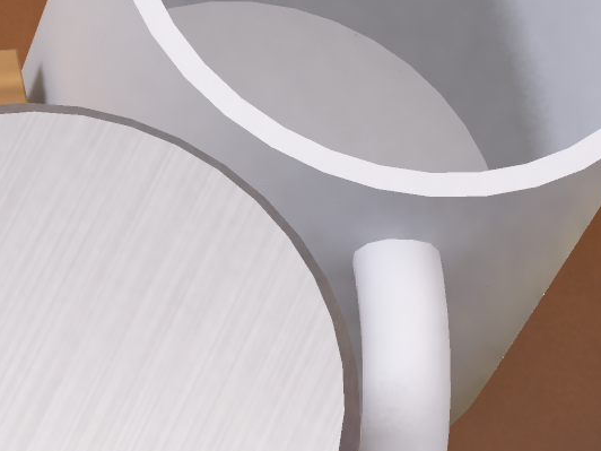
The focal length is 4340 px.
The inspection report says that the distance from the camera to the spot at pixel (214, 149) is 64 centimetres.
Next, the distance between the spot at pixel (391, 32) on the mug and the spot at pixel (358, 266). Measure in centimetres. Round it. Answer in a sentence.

Between the spot at pixel (391, 32) on the mug and the spot at pixel (358, 266), the distance is 12 centimetres.

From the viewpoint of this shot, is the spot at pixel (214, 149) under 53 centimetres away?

No

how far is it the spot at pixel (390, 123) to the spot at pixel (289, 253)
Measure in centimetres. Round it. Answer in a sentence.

The straight-line distance between the spot at pixel (390, 123) and the spot at pixel (289, 253) is 23 centimetres.

